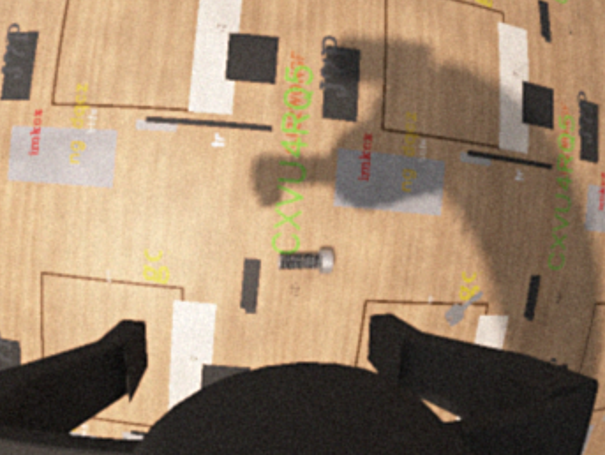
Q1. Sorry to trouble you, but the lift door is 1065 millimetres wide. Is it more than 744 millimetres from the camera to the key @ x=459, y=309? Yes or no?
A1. no

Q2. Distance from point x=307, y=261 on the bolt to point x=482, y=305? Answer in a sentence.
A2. Measured in 3D, the distance from point x=307, y=261 on the bolt to point x=482, y=305 is 220 millimetres.

